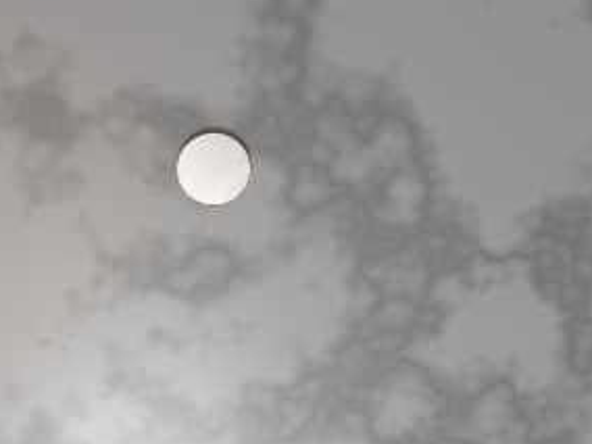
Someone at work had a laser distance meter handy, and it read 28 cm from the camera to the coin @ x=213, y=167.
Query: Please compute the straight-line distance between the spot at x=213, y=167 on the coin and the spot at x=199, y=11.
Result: 5 cm
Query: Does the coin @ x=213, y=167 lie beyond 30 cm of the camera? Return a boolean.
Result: false
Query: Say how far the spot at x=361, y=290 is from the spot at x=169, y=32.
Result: 10 cm
